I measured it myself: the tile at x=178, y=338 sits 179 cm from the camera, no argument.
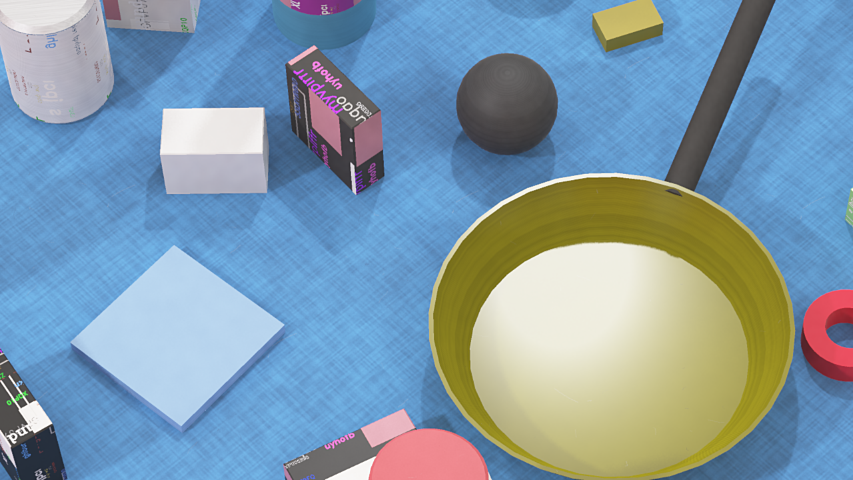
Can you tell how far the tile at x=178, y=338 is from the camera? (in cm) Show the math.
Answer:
Distance from the camera = 179.0 cm (given)
No estimate is needed, so the answer is 179.0 cm.
